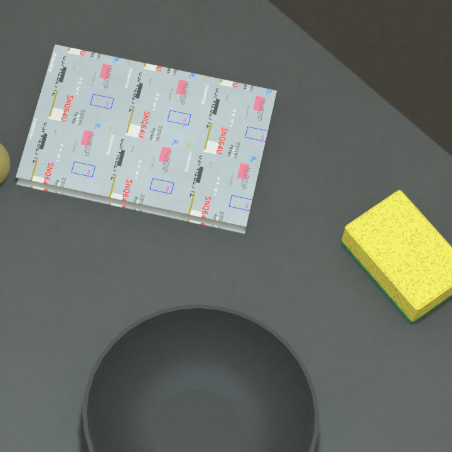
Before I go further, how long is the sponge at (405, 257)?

0.09 metres

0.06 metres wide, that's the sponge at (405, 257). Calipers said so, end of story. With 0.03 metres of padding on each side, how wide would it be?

0.12 metres

